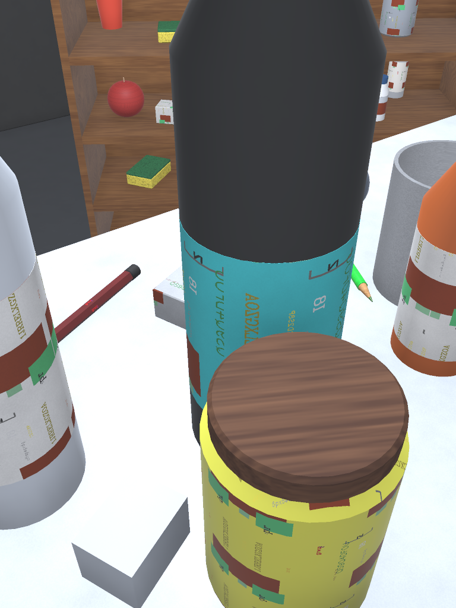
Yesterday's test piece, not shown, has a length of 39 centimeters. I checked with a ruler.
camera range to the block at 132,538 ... 29 centimeters.
